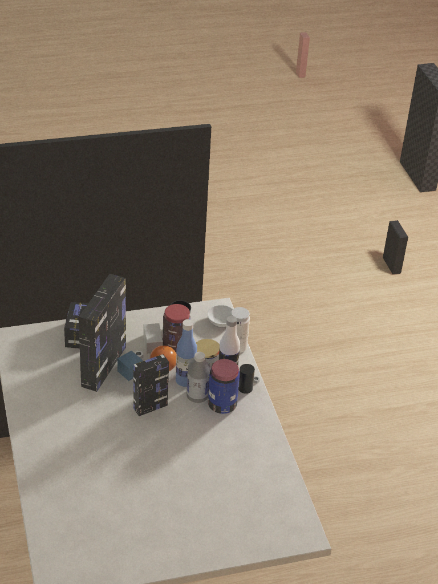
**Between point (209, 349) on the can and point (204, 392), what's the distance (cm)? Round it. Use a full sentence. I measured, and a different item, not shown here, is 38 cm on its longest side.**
The 3D distance between point (209, 349) on the can and point (204, 392) comes to 19 cm.

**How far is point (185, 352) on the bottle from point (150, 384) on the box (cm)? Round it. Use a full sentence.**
Going straight from point (185, 352) on the bottle to point (150, 384) on the box covers 15 cm.

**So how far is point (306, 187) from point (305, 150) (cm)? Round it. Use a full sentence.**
The 3D distance between point (306, 187) and point (305, 150) comes to 34 cm.

